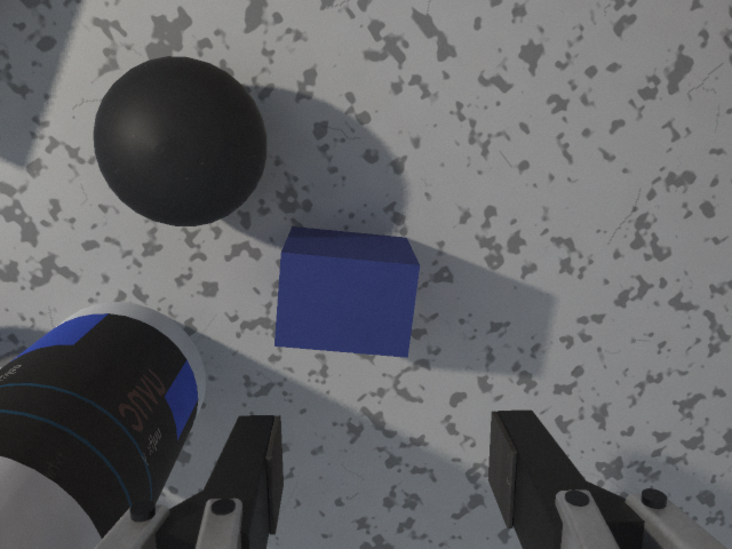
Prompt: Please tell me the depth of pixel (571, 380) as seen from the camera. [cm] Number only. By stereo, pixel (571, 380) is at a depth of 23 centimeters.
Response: 23

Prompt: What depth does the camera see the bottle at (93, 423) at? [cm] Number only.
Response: 14.8

